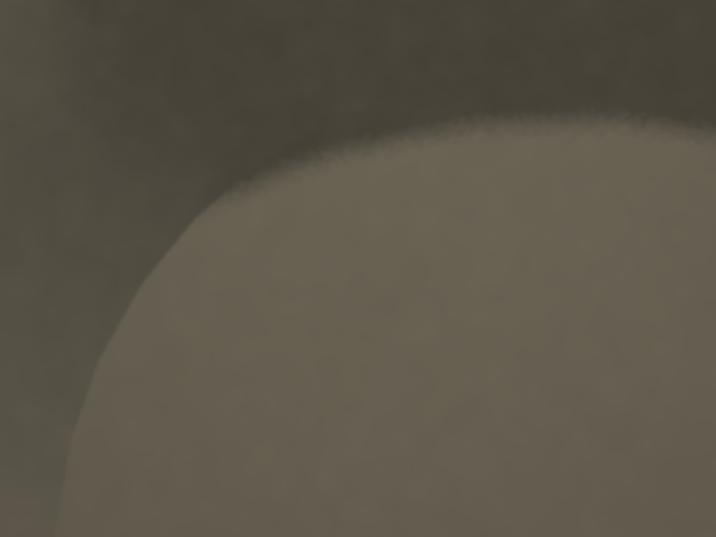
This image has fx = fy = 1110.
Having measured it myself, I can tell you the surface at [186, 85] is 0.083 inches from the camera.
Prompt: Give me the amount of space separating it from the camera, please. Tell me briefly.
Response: About 4.3 inches, going by the photo. Is 0.083 inches a typo?

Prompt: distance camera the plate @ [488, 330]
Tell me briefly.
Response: About 4.3 inches.

